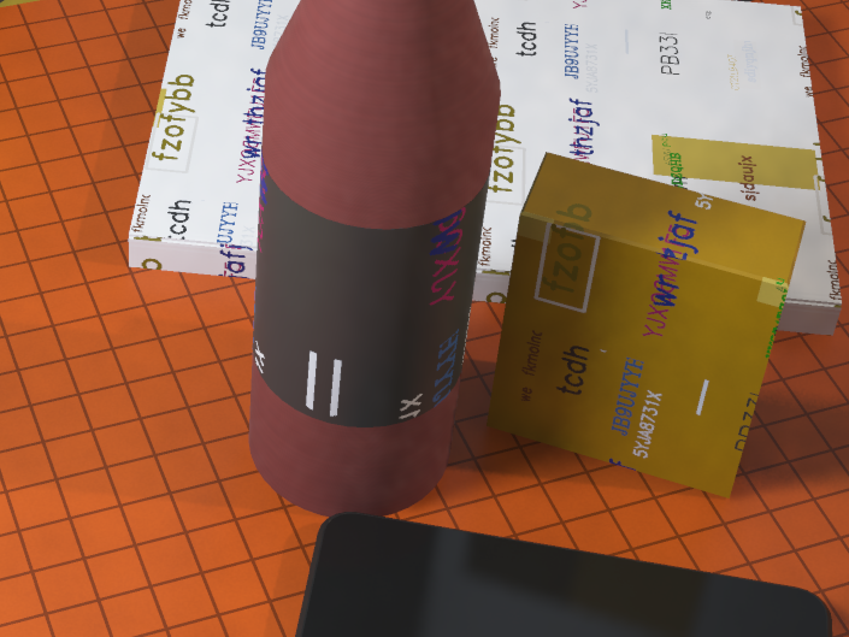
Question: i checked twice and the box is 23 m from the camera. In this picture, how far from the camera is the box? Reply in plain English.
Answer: About 23.1 in, going by the photo. Is 23 m a typo?

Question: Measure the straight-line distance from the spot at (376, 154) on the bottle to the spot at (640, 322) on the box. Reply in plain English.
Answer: My estimate is 4.5 in.

